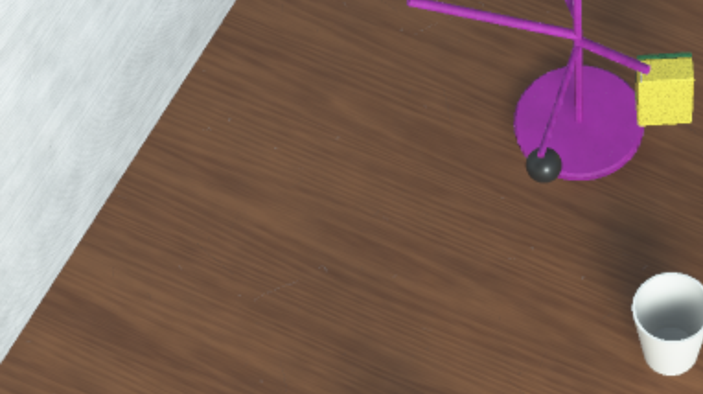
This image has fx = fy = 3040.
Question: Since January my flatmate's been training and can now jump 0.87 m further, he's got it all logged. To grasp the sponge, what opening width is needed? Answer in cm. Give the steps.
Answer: Depth ≈ 335.3 cm
Endpoints: (635, 88), (692, 88)
Apparent size = 692 − 635 = 57 px
Actual size = depth × apparent size ÷ focal length = 335.3 × 57 ÷ 3040 = 6.3 cm
